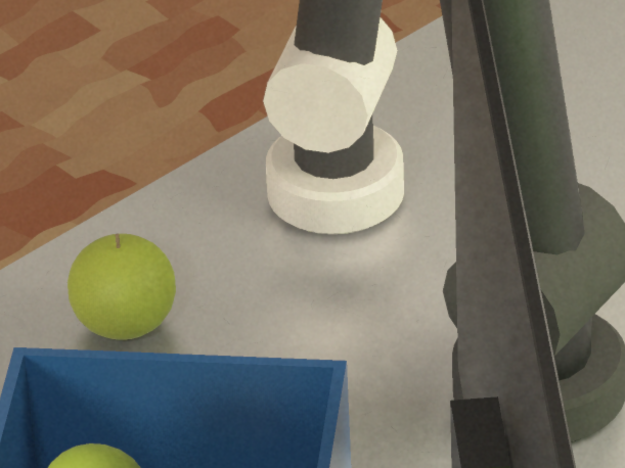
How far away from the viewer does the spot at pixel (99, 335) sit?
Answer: Somewhere near 8 ft.
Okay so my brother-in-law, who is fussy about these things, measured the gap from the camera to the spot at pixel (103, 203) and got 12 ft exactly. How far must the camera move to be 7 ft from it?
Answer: That comes to 5 ft.
